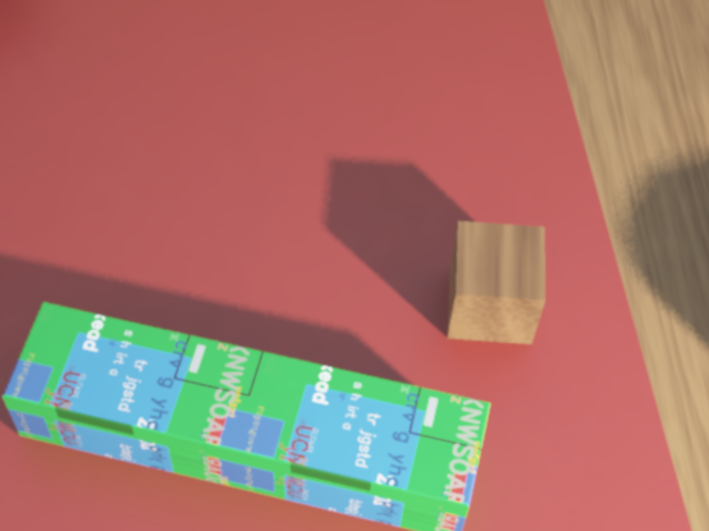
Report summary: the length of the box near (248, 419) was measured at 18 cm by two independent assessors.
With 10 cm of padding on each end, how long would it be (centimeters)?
38 cm.
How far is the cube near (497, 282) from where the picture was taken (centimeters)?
Approximately 51 cm.
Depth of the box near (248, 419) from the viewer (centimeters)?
Approximately 47.9 cm.
